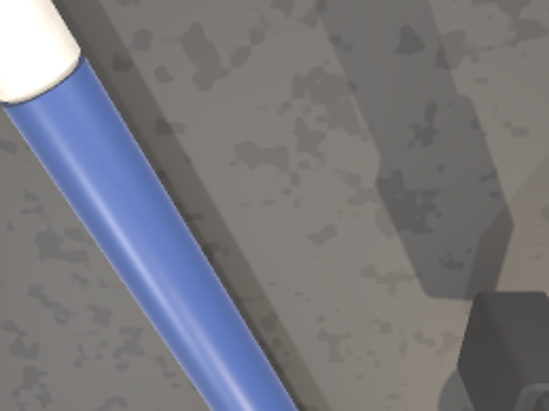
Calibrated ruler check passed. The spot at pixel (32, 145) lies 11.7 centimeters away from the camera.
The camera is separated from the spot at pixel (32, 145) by 11.7 centimeters.
